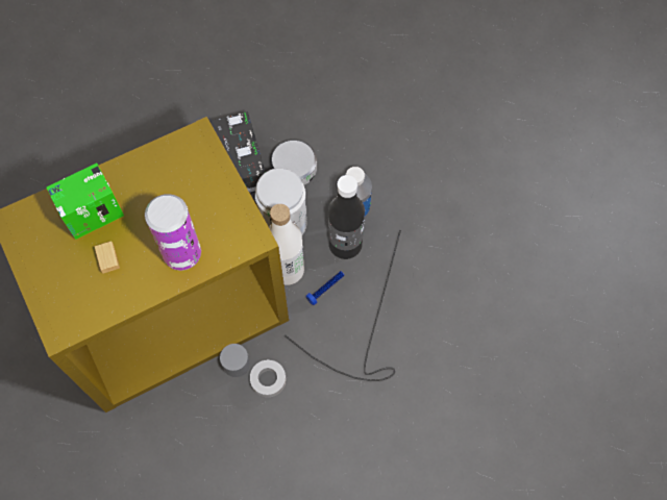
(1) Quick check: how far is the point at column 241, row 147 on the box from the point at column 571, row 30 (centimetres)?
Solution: 71 centimetres
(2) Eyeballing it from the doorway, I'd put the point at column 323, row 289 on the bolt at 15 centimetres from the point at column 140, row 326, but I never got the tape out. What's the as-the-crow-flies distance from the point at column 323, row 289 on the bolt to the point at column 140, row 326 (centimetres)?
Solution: 32 centimetres
